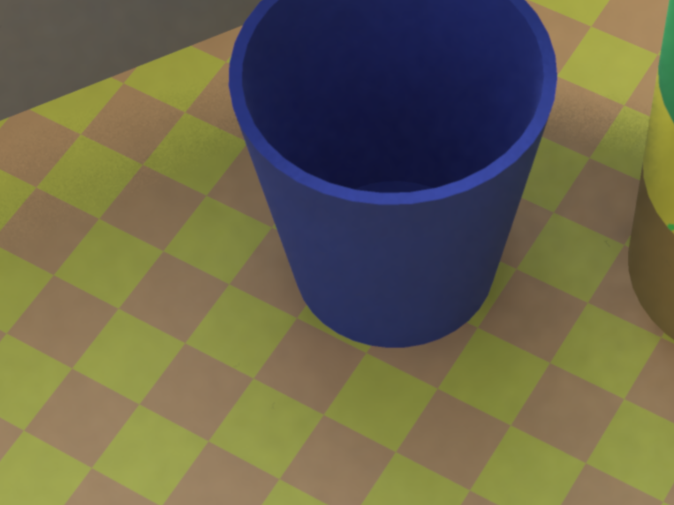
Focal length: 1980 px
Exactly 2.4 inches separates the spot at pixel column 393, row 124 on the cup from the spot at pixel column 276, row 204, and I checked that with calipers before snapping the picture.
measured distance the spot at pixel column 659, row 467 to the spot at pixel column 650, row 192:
2.6 inches
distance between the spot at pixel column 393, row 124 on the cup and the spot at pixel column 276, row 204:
2.4 inches
